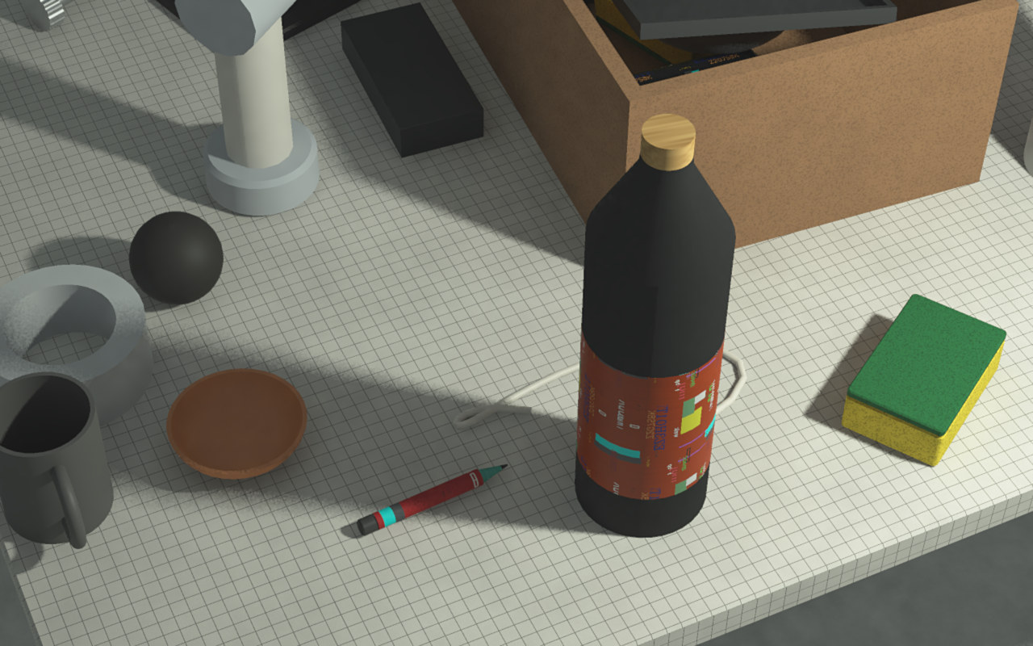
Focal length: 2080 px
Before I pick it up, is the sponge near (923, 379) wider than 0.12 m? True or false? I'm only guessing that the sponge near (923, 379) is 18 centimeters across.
False.
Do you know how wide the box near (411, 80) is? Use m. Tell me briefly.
0.07 m
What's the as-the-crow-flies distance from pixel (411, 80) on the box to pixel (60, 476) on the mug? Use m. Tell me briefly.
~0.49 m
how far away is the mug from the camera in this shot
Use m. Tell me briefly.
Depth: 1.28 m.
